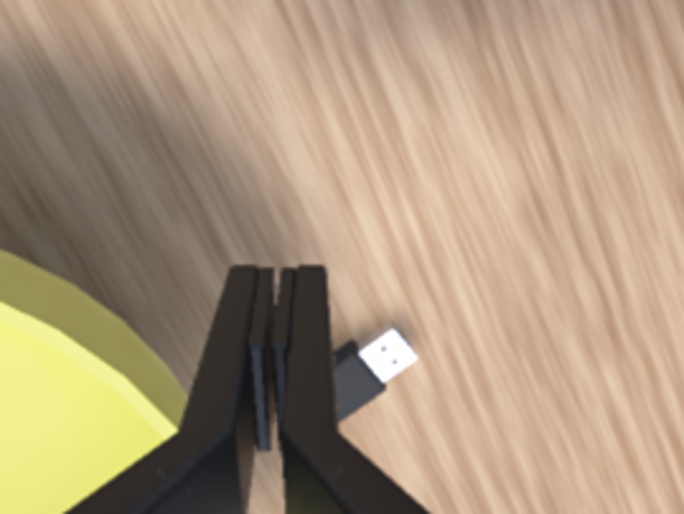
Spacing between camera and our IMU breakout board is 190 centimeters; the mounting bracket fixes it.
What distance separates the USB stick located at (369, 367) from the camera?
22.3 centimeters
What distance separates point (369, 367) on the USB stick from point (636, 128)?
9.9 centimeters
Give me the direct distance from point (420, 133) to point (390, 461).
10.3 centimeters
